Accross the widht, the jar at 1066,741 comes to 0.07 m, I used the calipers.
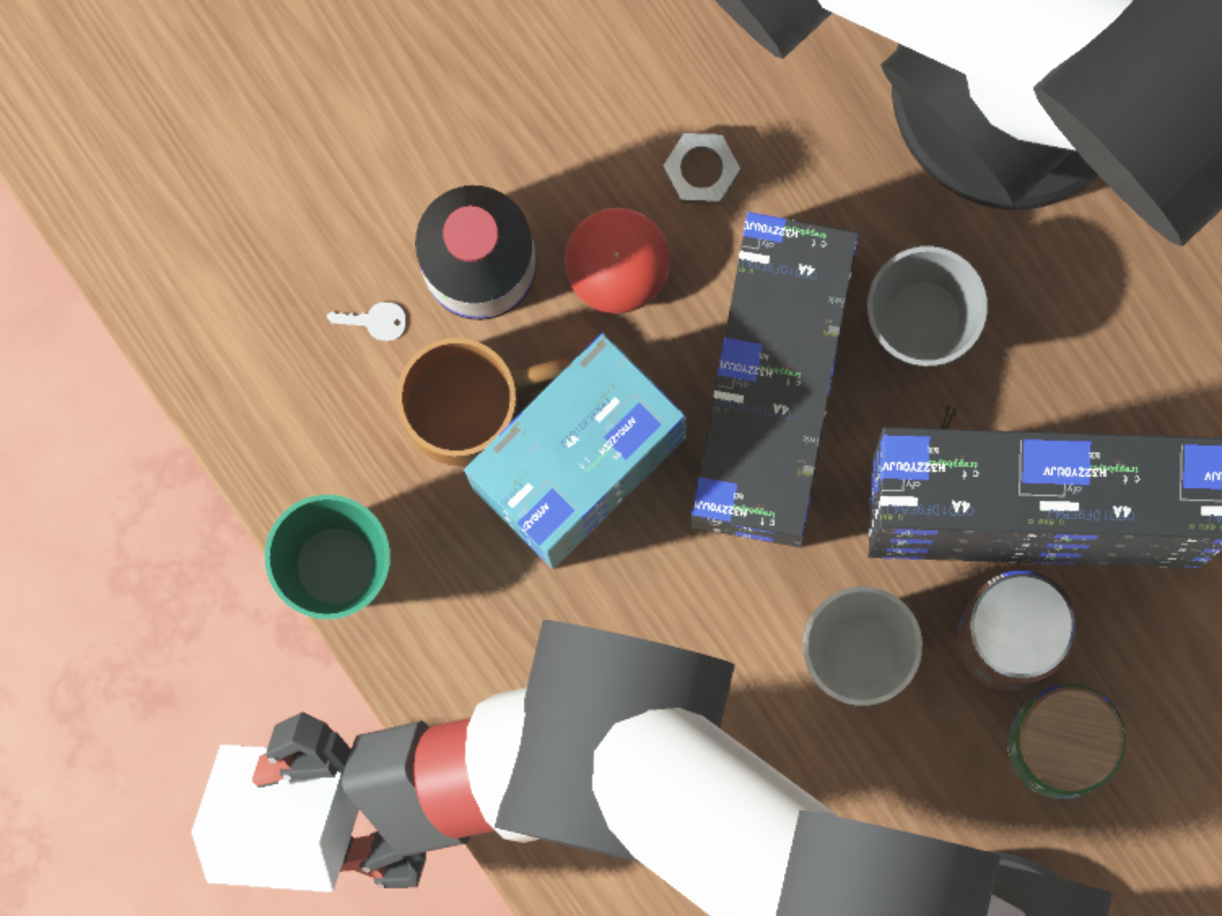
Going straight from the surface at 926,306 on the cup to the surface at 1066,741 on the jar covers 0.29 m.
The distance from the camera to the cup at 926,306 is 4.44 m.
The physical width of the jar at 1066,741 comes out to 0.07 m.
